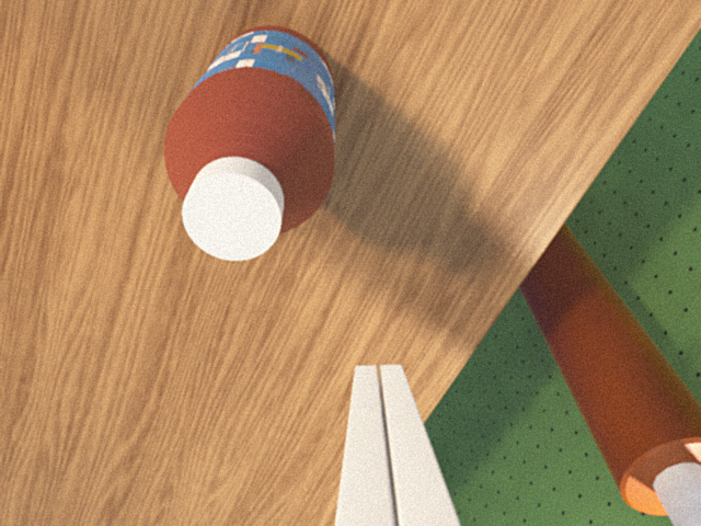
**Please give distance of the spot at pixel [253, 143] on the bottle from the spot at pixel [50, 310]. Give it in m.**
0.258

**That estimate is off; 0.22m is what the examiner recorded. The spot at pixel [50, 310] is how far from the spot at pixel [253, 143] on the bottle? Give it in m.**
0.22

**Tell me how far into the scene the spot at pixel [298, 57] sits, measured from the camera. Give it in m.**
0.213

